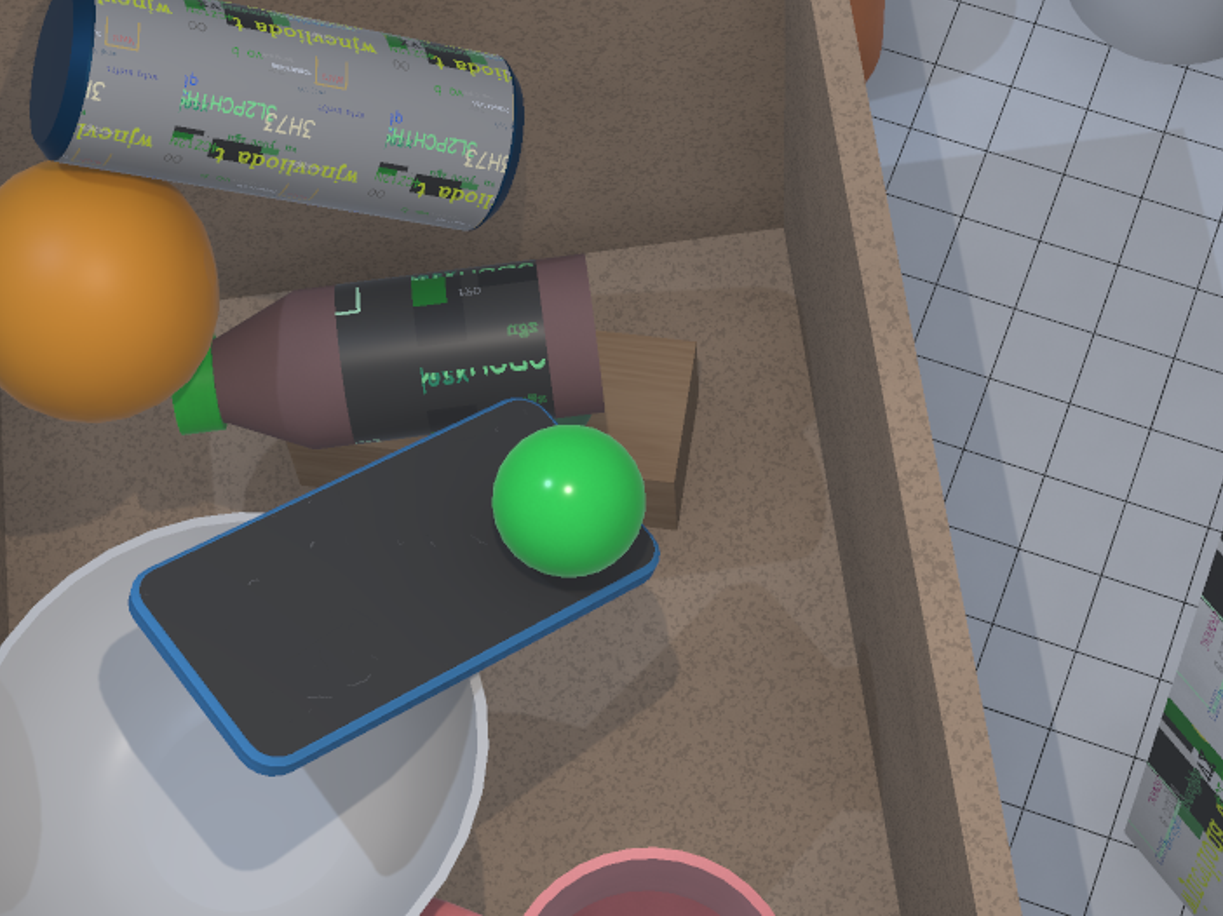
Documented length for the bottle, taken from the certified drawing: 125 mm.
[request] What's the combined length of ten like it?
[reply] 1250 mm.
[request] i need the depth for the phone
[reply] 847 mm.
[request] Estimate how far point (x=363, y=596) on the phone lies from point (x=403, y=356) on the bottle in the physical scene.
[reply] 94 mm.
